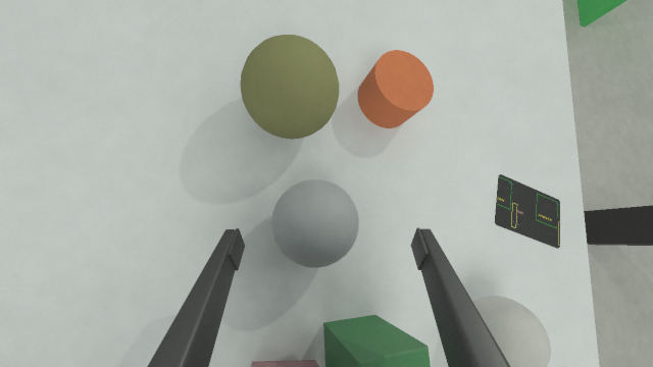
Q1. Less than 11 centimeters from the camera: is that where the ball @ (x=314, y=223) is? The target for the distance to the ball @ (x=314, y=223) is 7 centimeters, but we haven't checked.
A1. no

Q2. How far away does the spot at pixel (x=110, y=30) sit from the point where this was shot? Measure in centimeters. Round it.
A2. 18 centimeters

